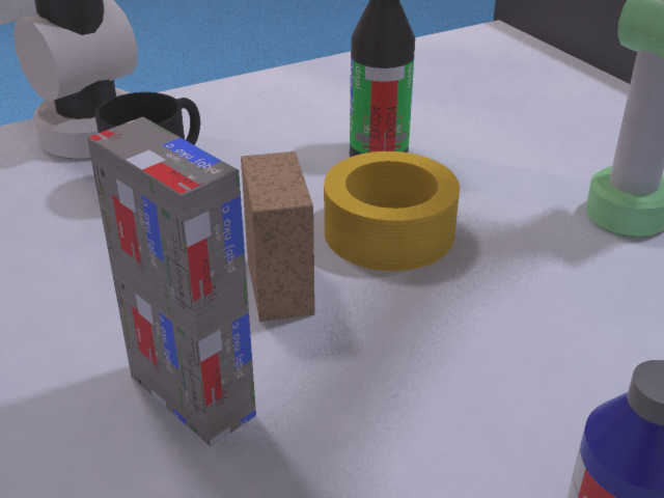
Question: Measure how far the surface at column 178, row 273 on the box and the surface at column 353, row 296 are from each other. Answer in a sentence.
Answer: The Euclidean distance from the surface at column 178, row 273 on the box to the surface at column 353, row 296 measures 0.217 m.

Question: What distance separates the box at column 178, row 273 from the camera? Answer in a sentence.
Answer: The box at column 178, row 273 is at a depth of 0.452 m.

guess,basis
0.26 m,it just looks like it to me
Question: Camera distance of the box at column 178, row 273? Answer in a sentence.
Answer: The box at column 178, row 273 sits 0.452 m from the camera.

